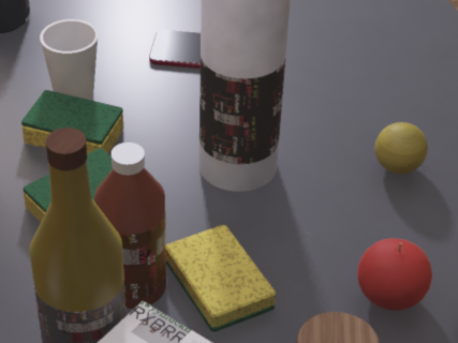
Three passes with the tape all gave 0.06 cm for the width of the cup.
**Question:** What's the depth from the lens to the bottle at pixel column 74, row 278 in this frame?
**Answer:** 0.878 m

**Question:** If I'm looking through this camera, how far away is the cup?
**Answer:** 1.282 m

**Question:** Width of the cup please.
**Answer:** That 0.06 cm doesn't fit this picture. I'd estimate 0.06 m.

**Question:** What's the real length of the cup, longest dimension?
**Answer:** 0.088 m

